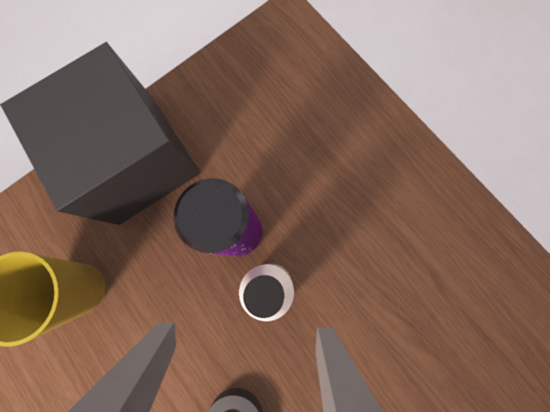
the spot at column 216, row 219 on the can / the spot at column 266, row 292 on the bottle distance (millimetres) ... 64
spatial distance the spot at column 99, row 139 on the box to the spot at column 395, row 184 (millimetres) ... 296
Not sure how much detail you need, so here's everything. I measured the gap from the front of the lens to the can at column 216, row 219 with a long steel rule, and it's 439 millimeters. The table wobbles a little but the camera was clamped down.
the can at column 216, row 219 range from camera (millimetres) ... 439
